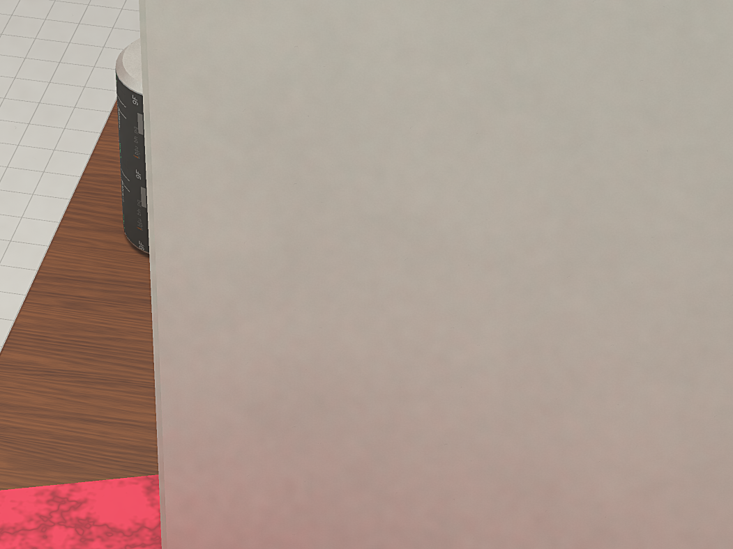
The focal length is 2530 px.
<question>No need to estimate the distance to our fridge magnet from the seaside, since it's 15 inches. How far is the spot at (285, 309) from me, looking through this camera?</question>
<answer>about 44 inches</answer>
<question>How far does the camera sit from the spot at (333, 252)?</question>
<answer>about 43 inches</answer>
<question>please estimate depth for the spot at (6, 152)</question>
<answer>about 103 inches</answer>
